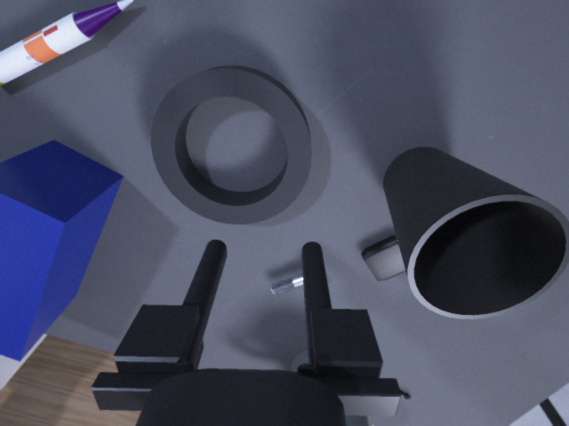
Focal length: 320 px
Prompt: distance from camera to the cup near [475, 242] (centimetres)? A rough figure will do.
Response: 20 centimetres.

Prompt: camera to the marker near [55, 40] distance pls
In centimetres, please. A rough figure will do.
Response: 19 centimetres.

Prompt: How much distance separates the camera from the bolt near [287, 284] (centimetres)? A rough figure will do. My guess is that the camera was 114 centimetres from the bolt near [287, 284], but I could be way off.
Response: 28 centimetres.

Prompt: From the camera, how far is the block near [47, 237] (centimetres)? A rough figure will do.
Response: 19 centimetres.

